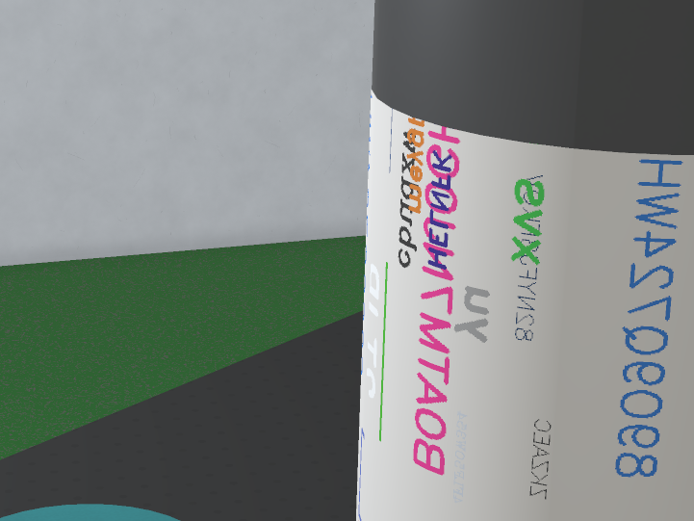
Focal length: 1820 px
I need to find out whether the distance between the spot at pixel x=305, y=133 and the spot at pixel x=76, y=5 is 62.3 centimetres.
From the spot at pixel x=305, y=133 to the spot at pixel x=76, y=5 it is 45.3 centimetres.
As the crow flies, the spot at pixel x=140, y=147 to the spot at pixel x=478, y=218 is 270.7 centimetres.
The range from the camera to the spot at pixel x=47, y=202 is 293 centimetres.
